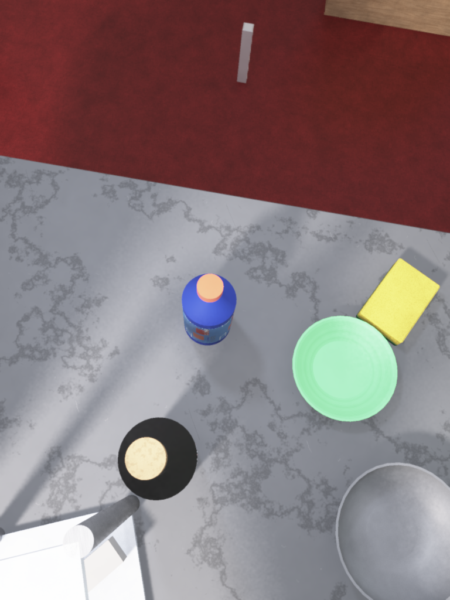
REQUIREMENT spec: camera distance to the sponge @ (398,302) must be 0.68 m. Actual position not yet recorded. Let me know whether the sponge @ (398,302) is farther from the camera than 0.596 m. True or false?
true

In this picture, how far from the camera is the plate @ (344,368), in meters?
The plate @ (344,368) is at a depth of 0.695 m.

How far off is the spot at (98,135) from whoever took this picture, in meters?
The camera sees the spot at (98,135) at a depth of 1.823 m.

